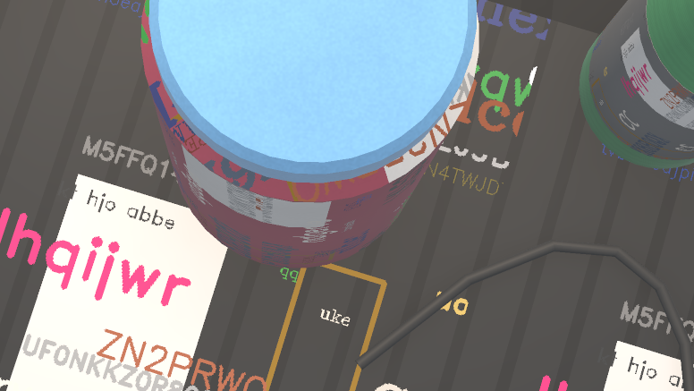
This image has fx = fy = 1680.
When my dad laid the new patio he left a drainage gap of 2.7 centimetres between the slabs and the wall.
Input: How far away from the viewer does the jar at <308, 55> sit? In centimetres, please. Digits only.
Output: 32.9
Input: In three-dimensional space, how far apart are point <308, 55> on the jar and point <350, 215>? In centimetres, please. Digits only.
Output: 5.6
